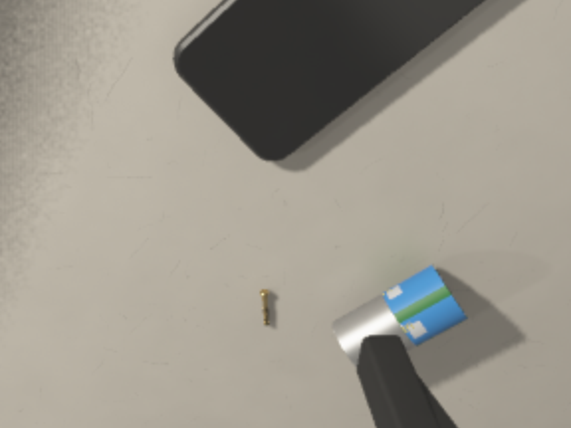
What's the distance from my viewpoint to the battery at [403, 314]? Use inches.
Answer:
14.6 in
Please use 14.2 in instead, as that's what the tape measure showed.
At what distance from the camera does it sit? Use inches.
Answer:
14.2 in
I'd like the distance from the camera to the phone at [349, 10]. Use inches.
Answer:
11.3 in
